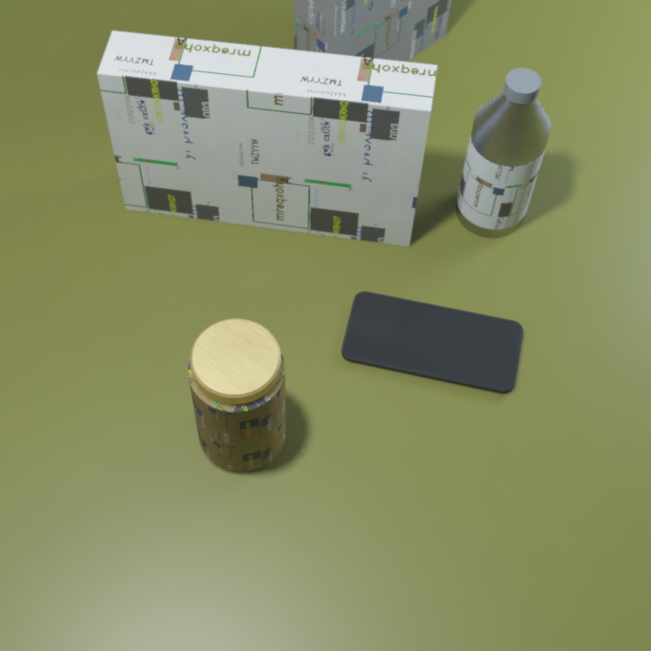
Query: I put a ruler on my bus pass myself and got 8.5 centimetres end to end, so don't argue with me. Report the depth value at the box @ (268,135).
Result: Roughly 98.5 centimetres.
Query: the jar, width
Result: Roughly 7.4 centimetres.
